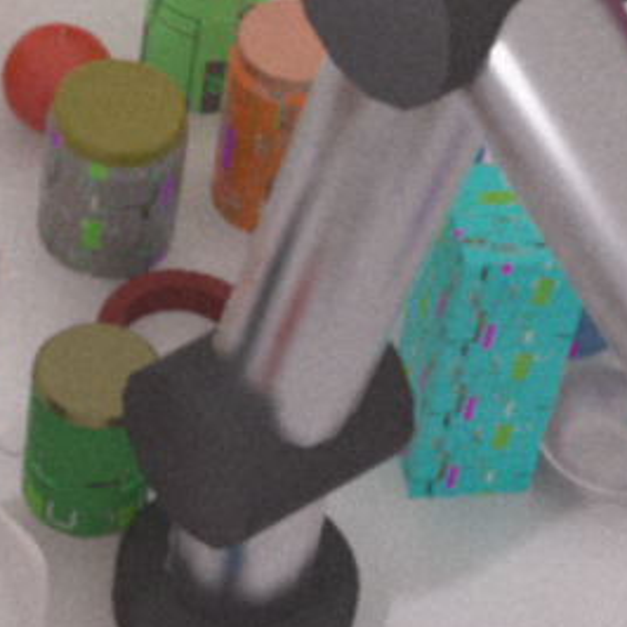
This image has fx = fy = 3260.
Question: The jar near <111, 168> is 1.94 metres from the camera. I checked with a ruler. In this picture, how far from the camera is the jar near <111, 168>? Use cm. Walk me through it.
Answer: Depth ≈ 194.0 cm (your figure)
No estimate is needed, so the answer is 194.0 cm.
